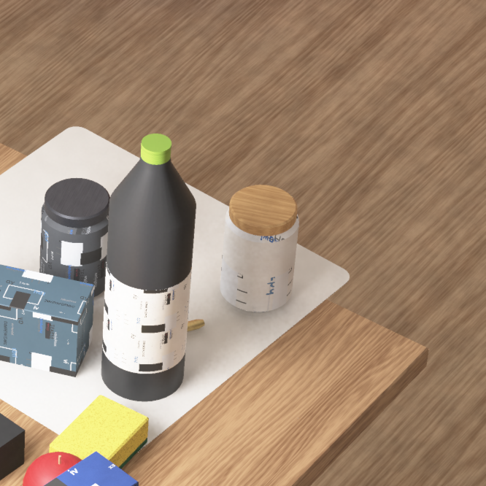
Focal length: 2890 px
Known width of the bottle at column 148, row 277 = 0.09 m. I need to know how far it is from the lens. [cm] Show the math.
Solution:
Physical span = 9.0 cm (from the question)
Endpoints: (106, 265), (191, 269)
Apparent span = √((191 - 106)² + (269 - 265)²) = 85 px
Distance from the camera = focal length × physical span / apparent span = 2890 × 9.0 / 85 = 306.0 cm
